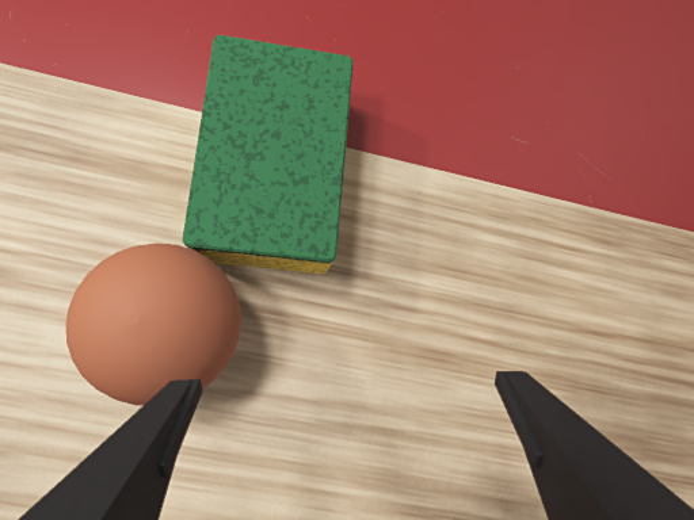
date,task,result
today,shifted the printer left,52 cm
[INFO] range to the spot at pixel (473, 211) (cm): 25
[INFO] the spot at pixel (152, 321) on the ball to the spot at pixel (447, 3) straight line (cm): 25
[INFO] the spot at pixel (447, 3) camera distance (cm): 28
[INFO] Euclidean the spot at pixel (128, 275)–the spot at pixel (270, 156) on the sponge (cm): 8
